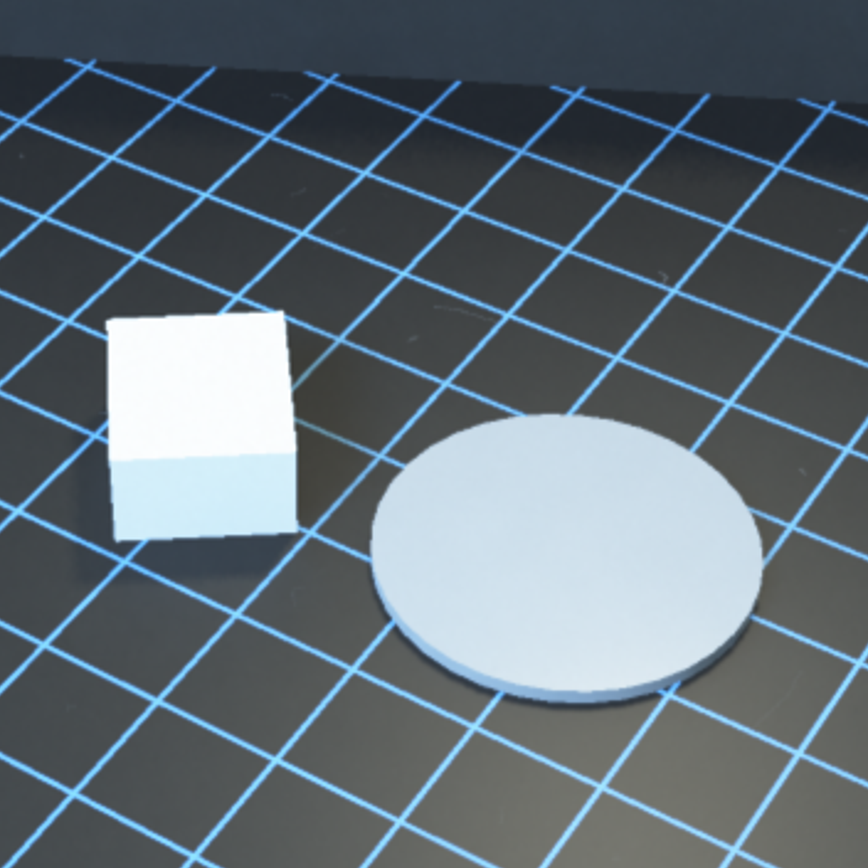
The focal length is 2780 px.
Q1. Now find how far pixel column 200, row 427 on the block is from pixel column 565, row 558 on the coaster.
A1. About 0.095 m.

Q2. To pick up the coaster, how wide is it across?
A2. About 0.095 m.

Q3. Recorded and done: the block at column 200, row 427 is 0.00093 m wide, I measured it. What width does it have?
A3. 0.00093 m can't be right. It looks like about 0.045 m.

